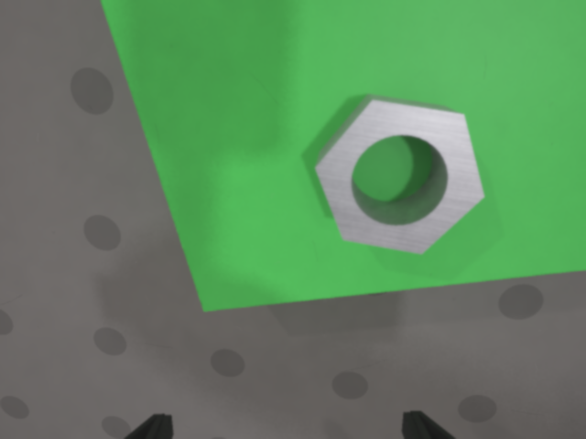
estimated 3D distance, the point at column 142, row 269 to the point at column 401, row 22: 13.5 cm
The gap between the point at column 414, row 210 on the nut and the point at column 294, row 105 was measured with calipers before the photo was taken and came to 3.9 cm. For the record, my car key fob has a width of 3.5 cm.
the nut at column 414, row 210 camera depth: 9.5 cm
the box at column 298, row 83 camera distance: 9.7 cm
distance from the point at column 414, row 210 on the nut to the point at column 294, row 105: 3.9 cm
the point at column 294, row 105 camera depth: 9.9 cm
